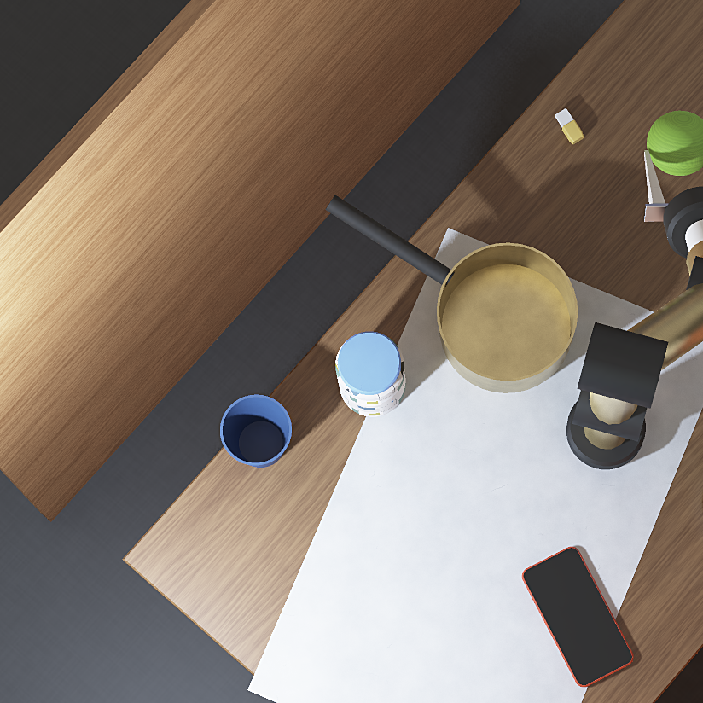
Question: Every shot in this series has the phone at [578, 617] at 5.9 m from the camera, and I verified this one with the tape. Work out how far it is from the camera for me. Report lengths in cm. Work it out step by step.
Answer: Distance = 590.0 cm, as given
Answer: 590.0 cm
